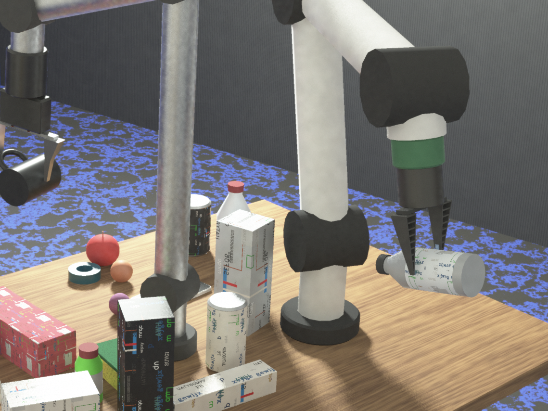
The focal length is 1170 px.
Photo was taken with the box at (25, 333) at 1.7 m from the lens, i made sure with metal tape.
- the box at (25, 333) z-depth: 1.7 m
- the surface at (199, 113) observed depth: 4.86 m
